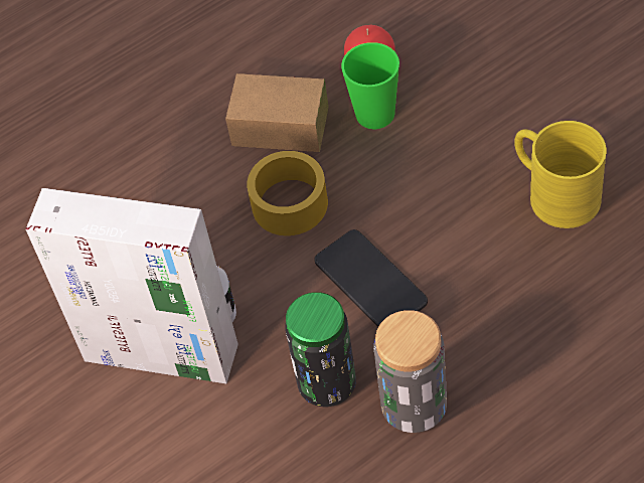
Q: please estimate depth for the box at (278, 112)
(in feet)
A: 6.3 feet.
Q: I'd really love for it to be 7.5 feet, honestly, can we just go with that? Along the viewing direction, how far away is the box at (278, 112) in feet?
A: 6.3 feet.
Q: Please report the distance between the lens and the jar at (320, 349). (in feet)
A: 5.4 feet.
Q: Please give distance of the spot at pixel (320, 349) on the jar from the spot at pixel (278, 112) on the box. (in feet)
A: 1.3 feet.
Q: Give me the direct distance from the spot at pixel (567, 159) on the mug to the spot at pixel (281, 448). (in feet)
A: 1.7 feet.
